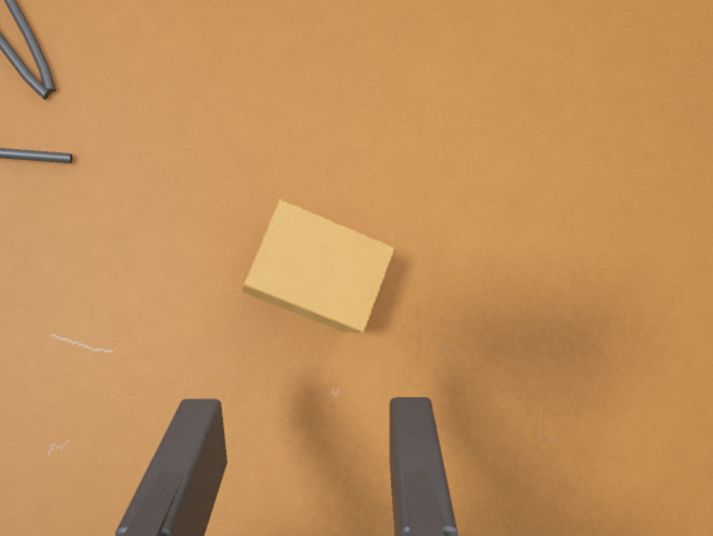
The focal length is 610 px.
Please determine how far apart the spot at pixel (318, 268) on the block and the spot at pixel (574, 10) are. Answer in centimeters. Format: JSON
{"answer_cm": 16.6}
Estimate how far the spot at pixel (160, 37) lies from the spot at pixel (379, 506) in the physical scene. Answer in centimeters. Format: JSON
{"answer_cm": 18.8}
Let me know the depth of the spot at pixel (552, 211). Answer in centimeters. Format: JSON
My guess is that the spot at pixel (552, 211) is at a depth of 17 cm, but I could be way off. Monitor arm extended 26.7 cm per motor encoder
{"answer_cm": 24.7}
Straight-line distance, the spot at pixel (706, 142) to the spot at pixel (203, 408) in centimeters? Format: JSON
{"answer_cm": 24.2}
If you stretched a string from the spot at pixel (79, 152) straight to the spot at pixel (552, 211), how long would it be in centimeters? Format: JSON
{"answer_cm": 18}
